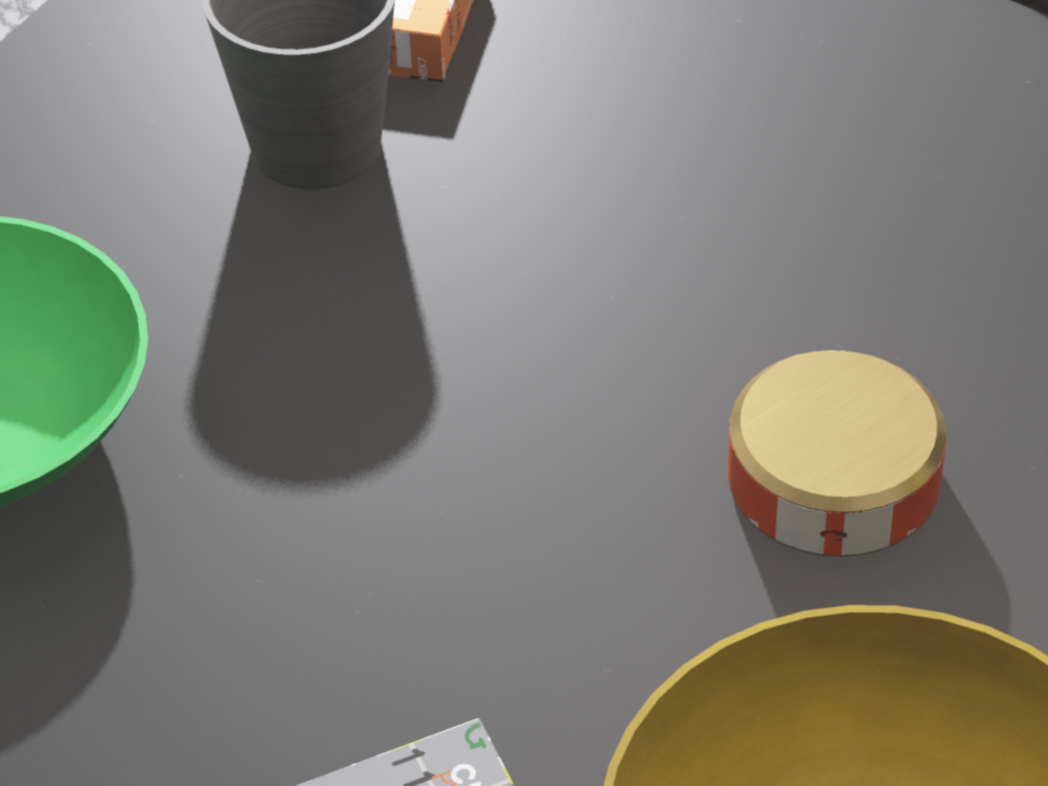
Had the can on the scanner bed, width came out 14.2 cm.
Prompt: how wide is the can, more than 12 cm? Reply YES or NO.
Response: YES

